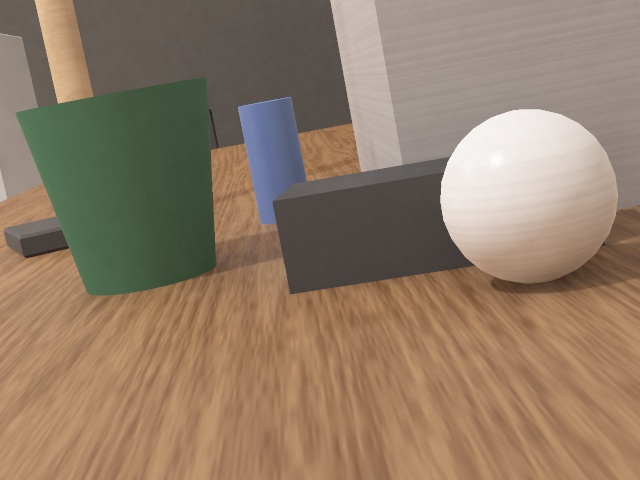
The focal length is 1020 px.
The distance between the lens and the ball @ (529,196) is 0.307 meters.
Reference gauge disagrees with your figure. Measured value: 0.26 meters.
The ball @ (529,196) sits 0.26 meters from the camera.
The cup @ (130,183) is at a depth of 0.376 meters.
